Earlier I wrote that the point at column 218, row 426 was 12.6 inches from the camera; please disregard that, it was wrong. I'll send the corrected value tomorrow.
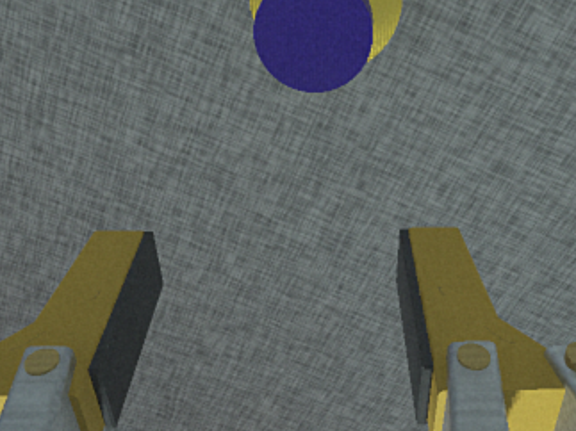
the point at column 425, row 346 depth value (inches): 3.6
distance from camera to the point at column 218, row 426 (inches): 17.4
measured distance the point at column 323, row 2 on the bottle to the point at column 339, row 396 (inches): 12.5
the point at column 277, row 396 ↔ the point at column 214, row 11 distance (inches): 9.9
